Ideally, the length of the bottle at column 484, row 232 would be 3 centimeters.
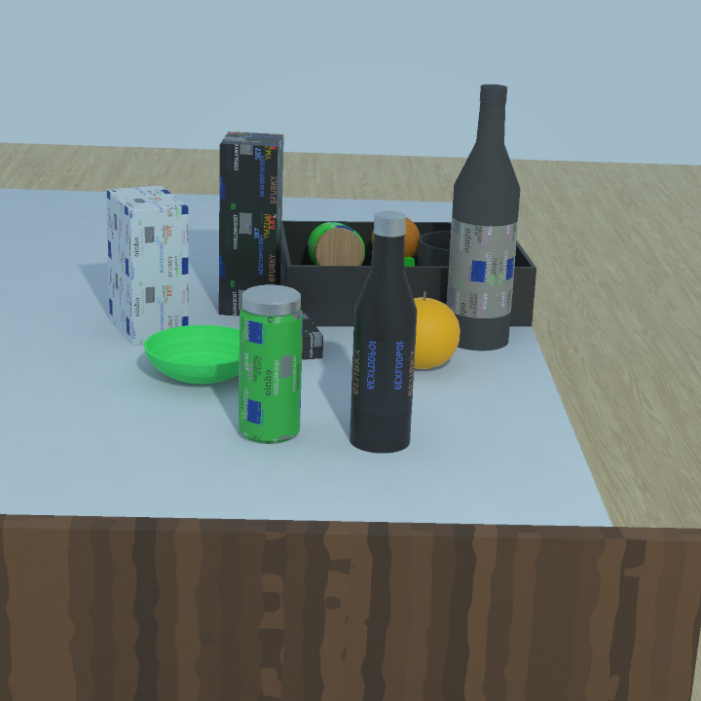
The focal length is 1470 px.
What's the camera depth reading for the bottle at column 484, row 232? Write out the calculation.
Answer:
Real span ~ 30.6 cm
Opposite edges: (476, 350), (493, 84)
Apparent span = sqrt((493 - 476)**2 + (350 - 84)**2) = 267 px
Depth = focal length * real span / apparent span = 1470 * 30.6 / 267 = 168.5 cm
